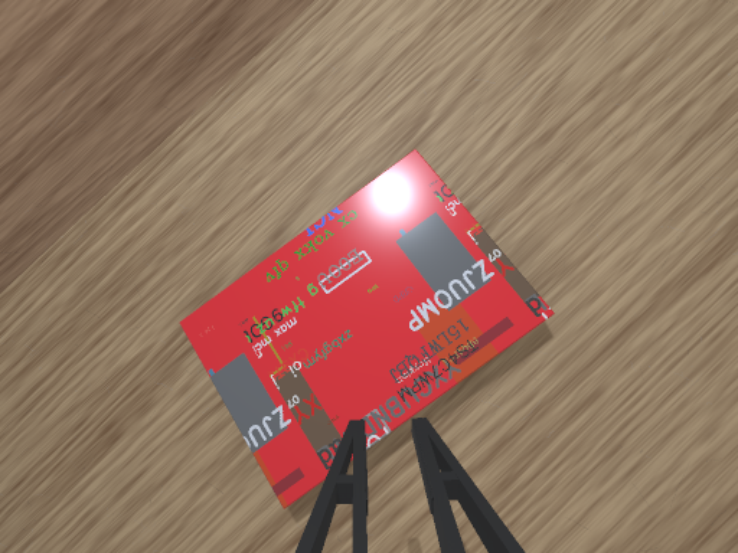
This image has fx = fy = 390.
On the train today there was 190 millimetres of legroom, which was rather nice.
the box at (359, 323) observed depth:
238 millimetres
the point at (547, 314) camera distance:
223 millimetres
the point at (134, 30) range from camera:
509 millimetres
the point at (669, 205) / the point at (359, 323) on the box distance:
212 millimetres
